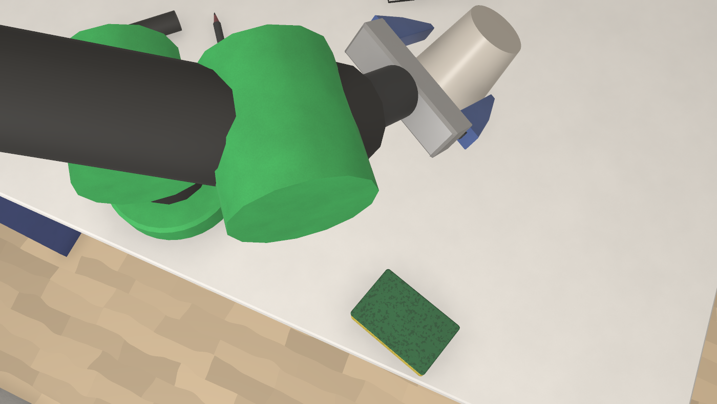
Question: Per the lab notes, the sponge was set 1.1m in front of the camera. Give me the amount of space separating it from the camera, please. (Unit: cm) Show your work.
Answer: Distance from the camera ≈ 110.0 cm (your figure)
So the depth is 110.0 cm.
